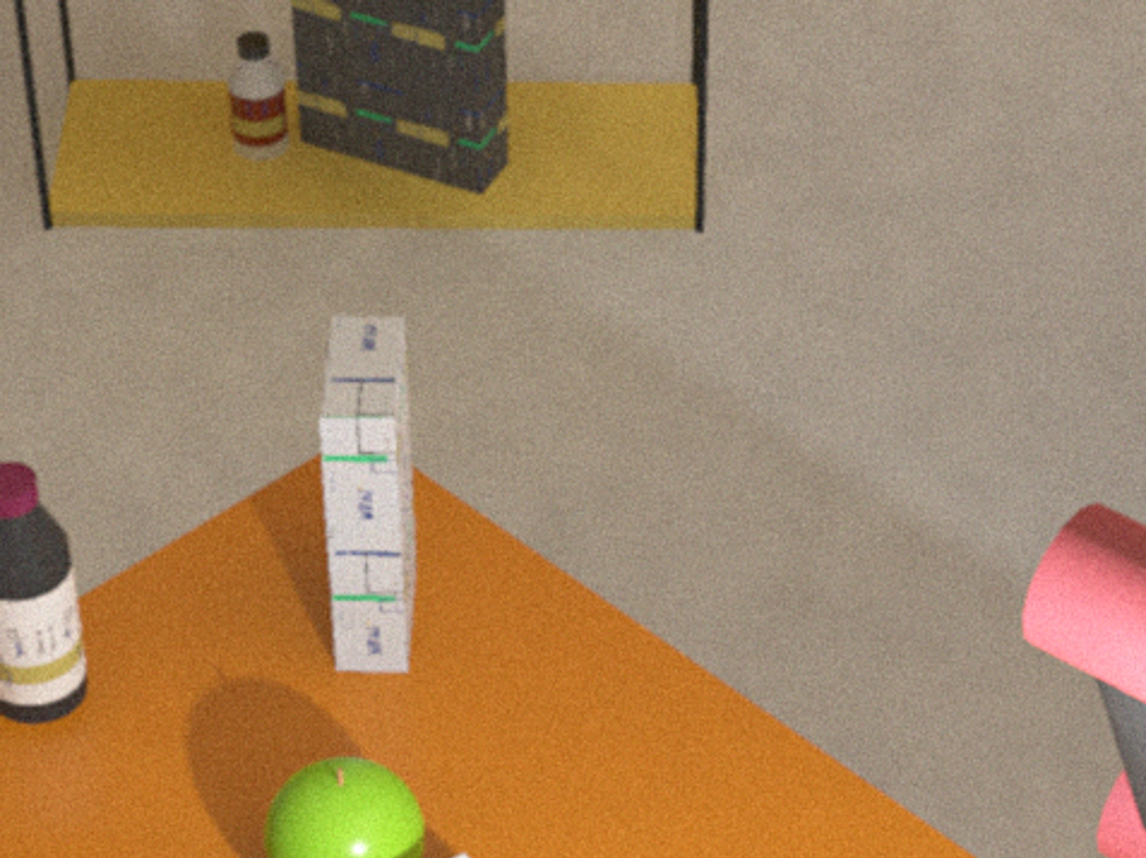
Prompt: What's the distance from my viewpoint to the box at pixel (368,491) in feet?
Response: 6.3 feet

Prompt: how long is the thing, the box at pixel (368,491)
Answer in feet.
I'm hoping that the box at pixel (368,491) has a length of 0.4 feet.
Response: 0.7 feet

